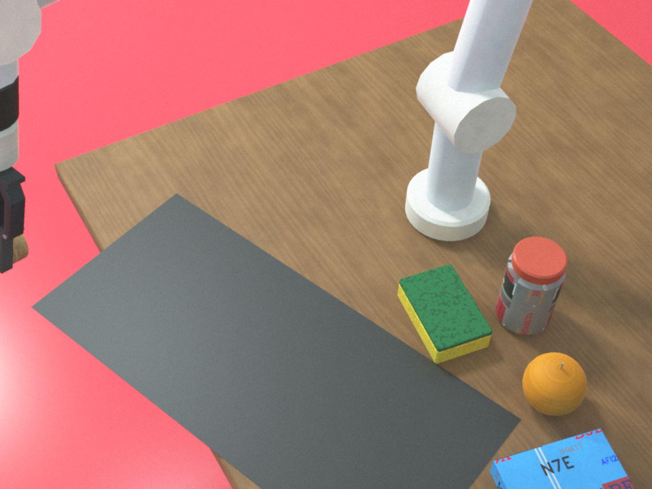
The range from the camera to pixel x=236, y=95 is 92.8 in.
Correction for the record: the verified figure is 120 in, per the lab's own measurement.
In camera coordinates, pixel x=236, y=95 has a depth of 120 in.
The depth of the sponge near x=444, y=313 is 53.2 in.
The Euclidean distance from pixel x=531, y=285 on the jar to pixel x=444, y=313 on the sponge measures 5.4 in.
